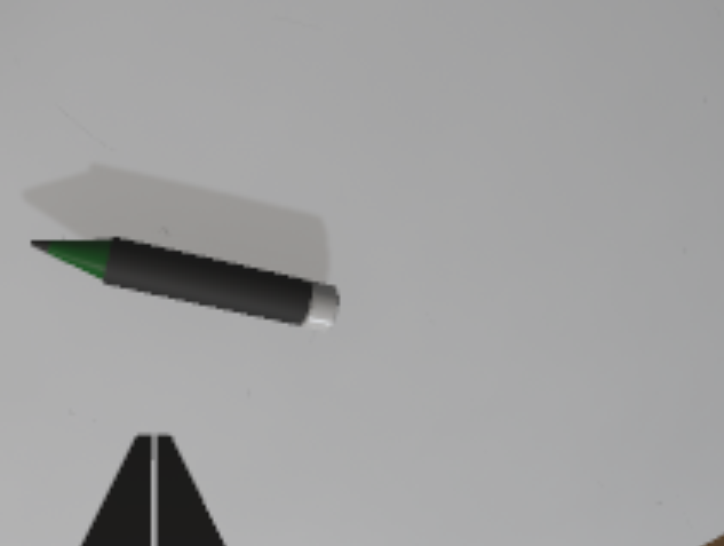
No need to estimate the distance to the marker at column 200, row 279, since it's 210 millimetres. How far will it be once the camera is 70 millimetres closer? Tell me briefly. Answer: Going by the figure you gave, it's 140 millimetres.
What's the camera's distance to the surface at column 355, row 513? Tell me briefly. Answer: In camera coordinates, the surface at column 355, row 513 has a depth of 279 millimetres.
